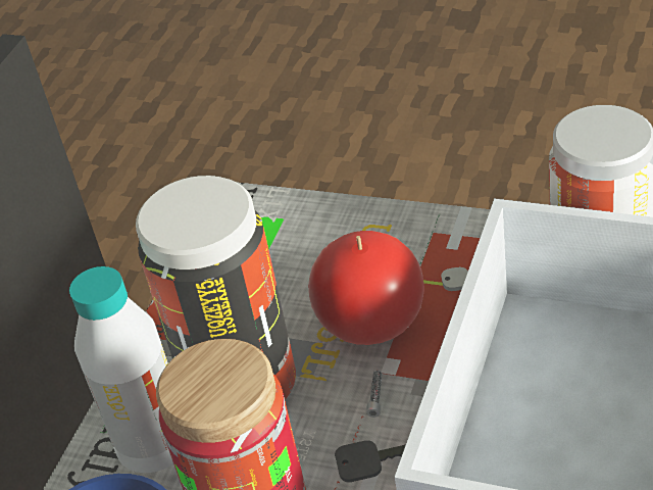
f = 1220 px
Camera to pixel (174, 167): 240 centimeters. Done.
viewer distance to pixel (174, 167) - 240 centimeters.
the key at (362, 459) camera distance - 74.3 centimeters.
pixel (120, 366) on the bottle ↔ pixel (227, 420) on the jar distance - 10.9 centimeters.
